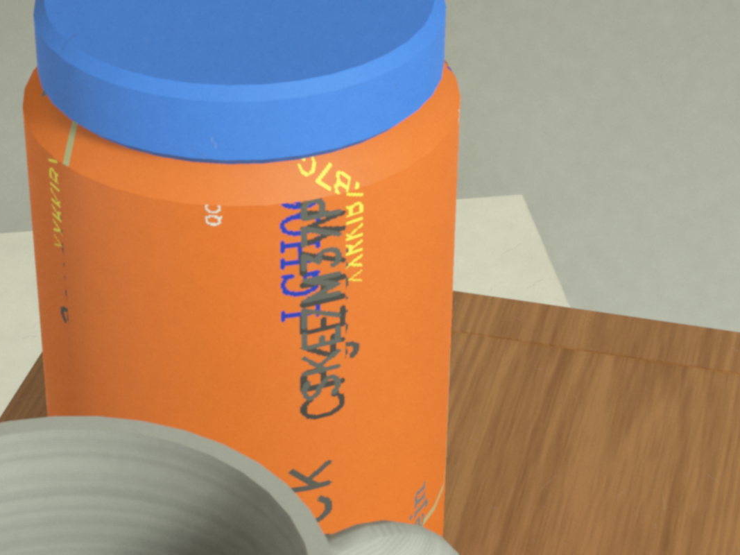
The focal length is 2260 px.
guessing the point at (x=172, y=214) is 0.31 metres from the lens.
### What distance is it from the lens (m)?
0.378 metres.

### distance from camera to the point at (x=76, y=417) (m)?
0.318 metres.

